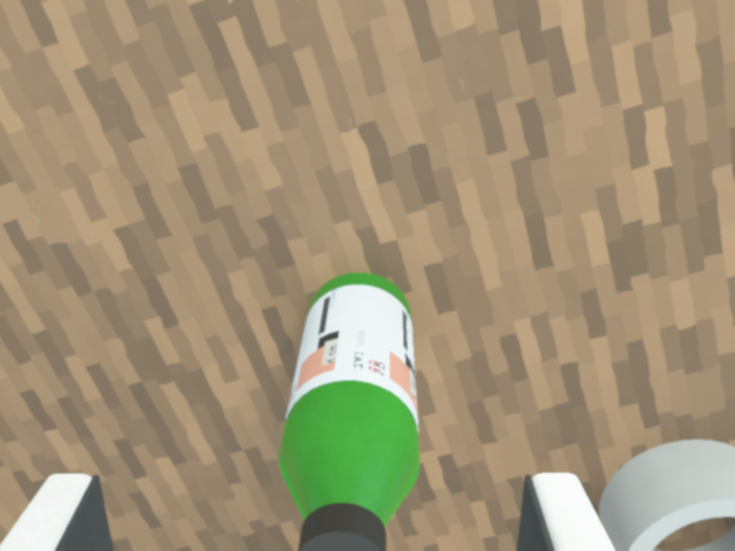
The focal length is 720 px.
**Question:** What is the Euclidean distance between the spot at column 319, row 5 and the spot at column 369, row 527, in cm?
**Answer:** They're about 22 cm apart.

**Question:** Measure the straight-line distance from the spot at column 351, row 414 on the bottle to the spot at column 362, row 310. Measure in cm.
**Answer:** Straight line: 7.8 cm.

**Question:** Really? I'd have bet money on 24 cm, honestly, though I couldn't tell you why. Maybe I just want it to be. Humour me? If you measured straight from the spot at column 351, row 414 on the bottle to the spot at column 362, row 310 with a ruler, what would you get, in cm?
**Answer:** Just about 7.8 cm.

